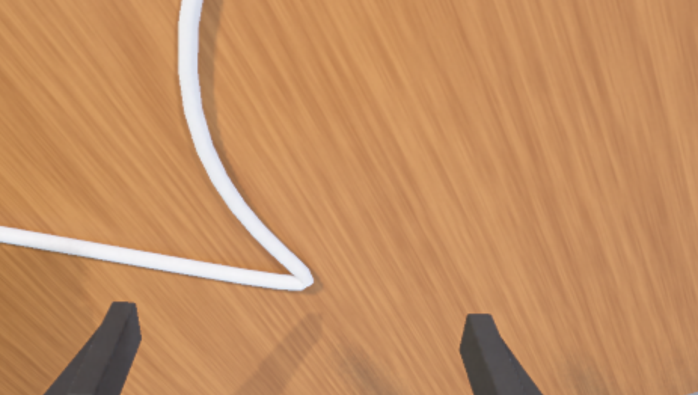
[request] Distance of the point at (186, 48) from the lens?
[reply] The point at (186, 48) sits about 0.131 metres away.
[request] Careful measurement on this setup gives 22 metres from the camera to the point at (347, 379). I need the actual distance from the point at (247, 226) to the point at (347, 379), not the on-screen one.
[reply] The distance is about 0.082 metres.
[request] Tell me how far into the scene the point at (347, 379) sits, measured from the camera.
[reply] It looks closer to 0.206 metres, so I'd double-check that 22 metres.
